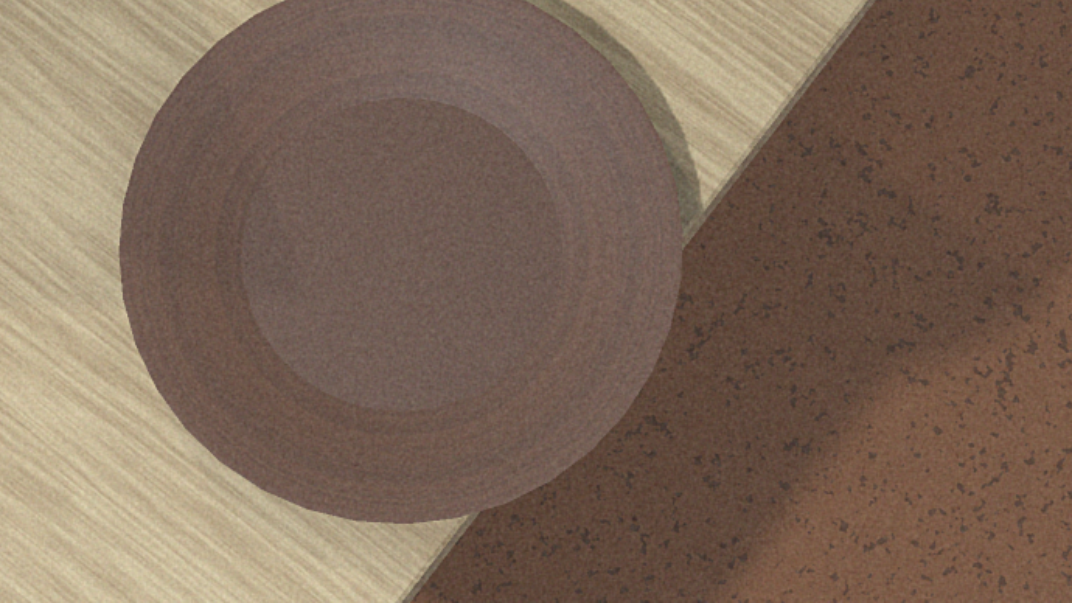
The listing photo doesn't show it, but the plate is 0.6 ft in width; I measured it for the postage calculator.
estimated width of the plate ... 0.6 ft
